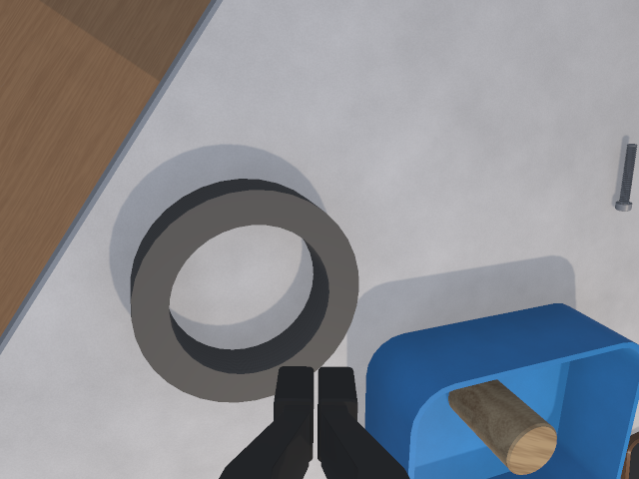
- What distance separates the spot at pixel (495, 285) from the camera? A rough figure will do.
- Approximately 32 cm.
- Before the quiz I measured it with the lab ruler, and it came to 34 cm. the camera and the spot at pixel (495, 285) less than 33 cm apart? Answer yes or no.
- No.
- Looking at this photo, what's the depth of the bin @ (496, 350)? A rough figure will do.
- Approximately 31 cm.
